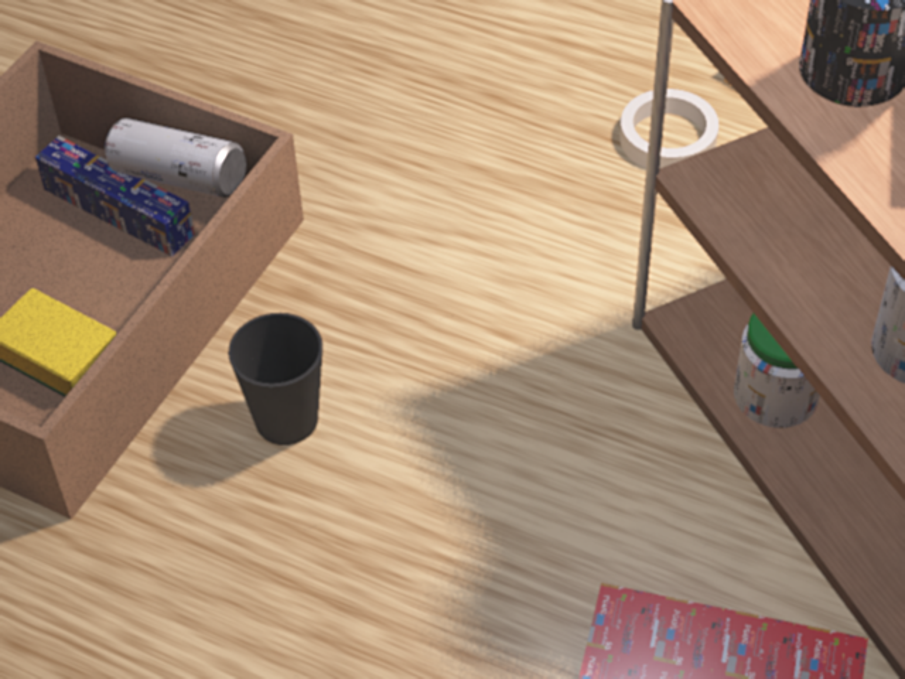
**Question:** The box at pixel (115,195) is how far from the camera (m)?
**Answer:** 1.72 metres

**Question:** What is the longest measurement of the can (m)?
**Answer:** 0.14 metres

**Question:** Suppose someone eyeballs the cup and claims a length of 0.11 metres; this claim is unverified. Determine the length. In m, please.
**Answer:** 0.12 metres

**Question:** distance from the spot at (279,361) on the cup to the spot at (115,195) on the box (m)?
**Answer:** 0.27 metres

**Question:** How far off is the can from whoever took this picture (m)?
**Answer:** 1.67 metres

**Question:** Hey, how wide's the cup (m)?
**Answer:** 0.07 metres

